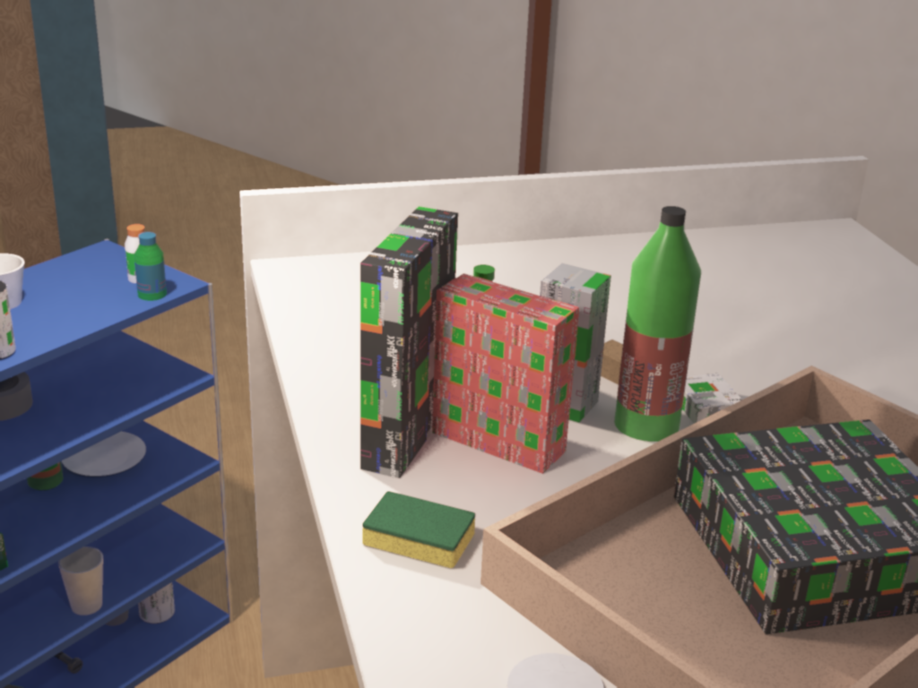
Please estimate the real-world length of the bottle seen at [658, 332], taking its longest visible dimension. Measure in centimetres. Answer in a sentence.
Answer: The longest visible dimension of the bottle seen at [658, 332] is 32 cm.
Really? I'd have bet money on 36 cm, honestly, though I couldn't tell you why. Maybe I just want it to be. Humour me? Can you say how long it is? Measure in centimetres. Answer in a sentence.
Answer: The true length of the bottle seen at [658, 332], not its pixel size, is 32 cm.
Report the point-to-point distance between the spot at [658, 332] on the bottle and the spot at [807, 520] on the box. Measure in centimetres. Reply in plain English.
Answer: Straight-line distance, the spot at [658, 332] on the bottle to the spot at [807, 520] on the box: 33 cm.
